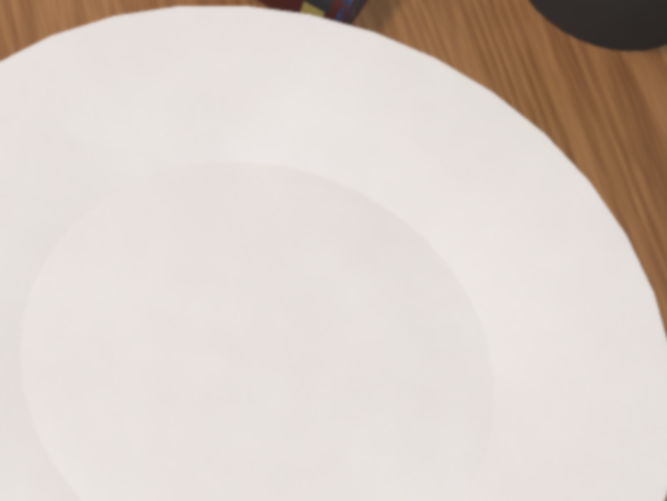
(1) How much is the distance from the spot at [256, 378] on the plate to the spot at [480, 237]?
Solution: 97 mm
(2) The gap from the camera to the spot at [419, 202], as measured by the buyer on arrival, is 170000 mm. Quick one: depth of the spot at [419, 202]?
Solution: I think there's been a mix-up: it looks like 716 mm, not 170000 mm.
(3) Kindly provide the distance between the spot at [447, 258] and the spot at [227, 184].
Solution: 78 mm
